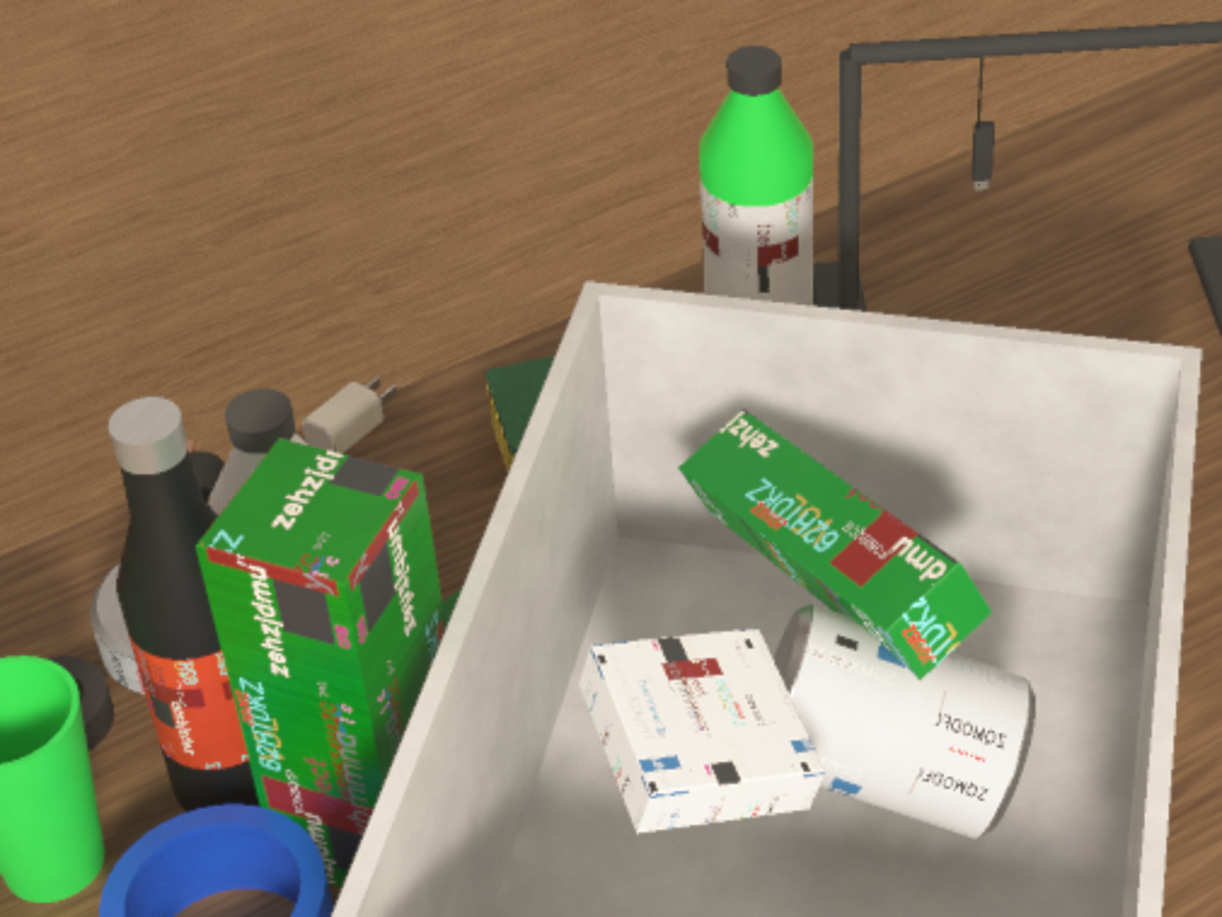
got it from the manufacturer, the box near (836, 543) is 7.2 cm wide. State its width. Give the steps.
True size = 7.2 cm (given)
No estimate is needed, so the answer is 7.2 cm.
